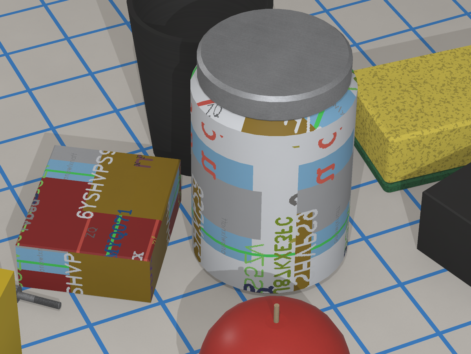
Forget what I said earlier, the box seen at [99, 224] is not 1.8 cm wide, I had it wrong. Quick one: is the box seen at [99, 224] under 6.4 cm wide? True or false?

false

